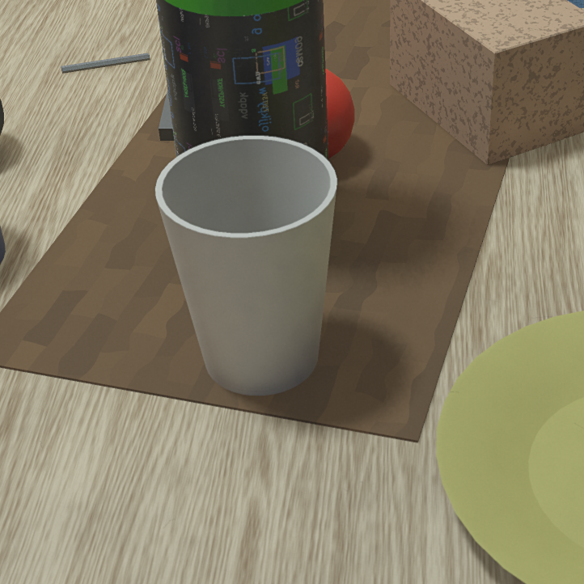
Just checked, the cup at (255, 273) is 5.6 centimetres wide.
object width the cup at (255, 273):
5.6 centimetres.
